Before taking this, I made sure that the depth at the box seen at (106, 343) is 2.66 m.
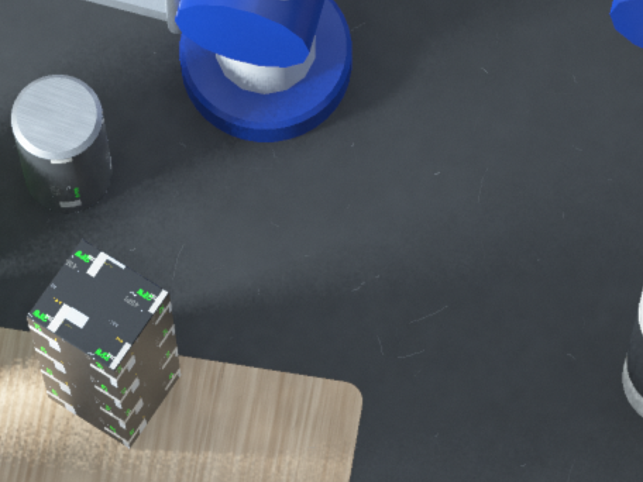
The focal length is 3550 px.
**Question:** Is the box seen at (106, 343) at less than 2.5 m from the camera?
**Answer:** no

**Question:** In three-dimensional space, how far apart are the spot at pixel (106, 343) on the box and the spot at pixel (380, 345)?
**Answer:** 0.3 m

